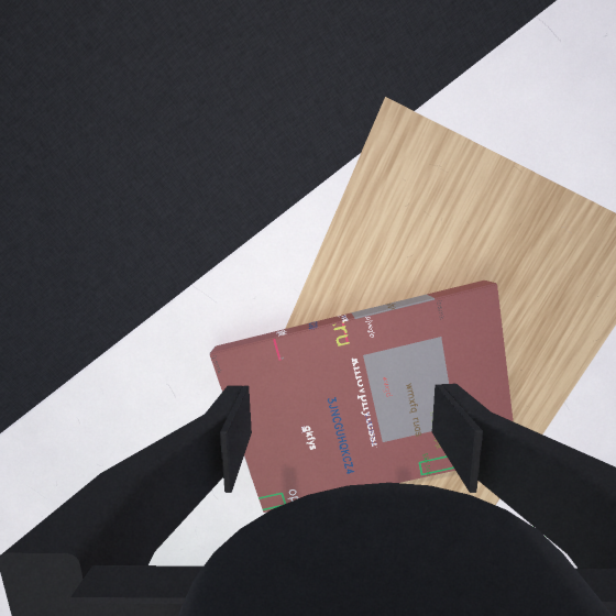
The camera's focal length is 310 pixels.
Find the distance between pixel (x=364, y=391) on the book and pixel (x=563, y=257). About 0.178 metres
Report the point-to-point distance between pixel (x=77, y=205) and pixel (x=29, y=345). About 0.586 metres
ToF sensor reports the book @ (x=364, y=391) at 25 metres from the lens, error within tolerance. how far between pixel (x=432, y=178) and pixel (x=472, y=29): About 1.197 metres
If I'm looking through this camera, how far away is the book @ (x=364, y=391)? I think there's been a mix-up: it looks like 0.236 metres, not 25 metres.
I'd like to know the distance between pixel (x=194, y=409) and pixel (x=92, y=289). About 1.163 metres
